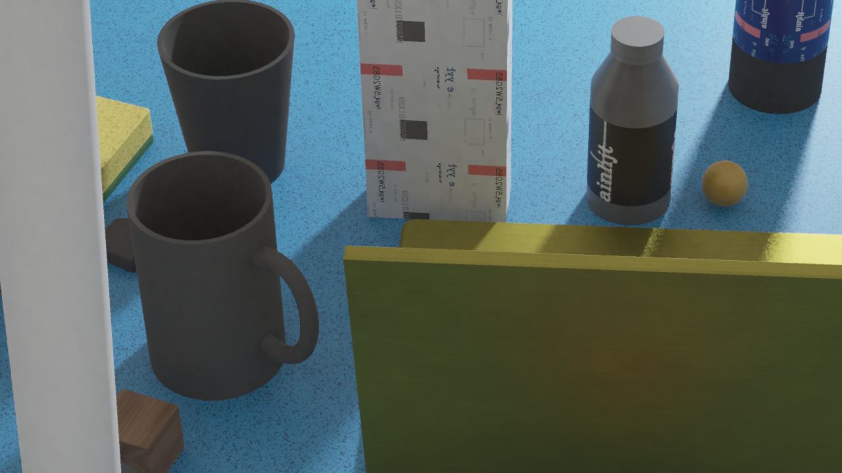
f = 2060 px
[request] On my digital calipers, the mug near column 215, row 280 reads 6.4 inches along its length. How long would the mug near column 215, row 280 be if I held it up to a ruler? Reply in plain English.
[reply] The overall length of the mug near column 215, row 280 works out to 6.4 inches.
